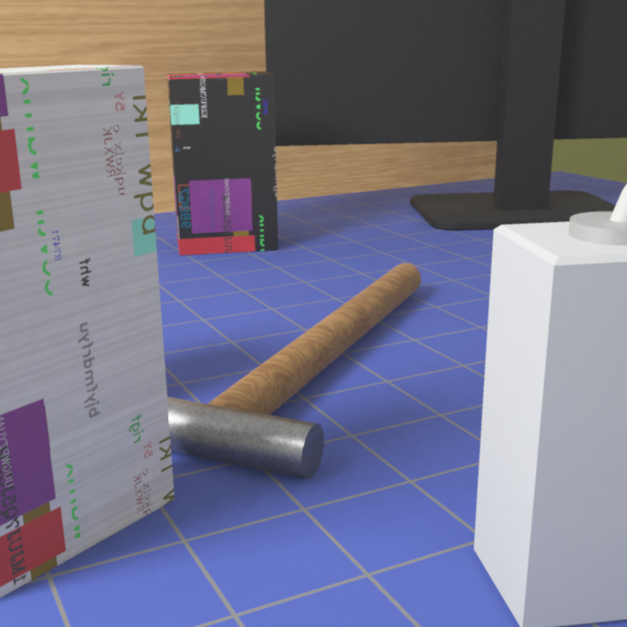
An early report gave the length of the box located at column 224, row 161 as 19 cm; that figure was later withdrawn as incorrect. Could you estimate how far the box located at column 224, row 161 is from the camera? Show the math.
Real span ~ 16.5 cm
Edges: (220, 73), (226, 253)
Apparent span = sqrt((226 - 220)**2 + (253 - 73)**2) = 180 px
Focal length ~ 880 px
Depth = focal length * real span / apparent span = 880 * 16.5 / 180 = 80.7 cm
